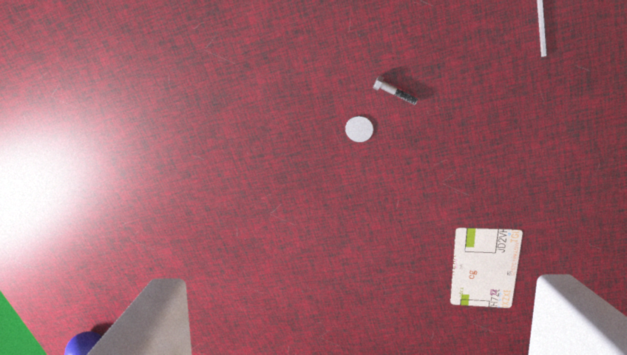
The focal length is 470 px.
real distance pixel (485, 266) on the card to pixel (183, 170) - 285 mm.
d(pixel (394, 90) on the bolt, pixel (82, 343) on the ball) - 440 mm.
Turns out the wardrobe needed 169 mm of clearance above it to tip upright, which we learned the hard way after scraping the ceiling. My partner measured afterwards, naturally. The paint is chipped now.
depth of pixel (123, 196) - 455 mm.
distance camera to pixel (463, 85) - 351 mm.
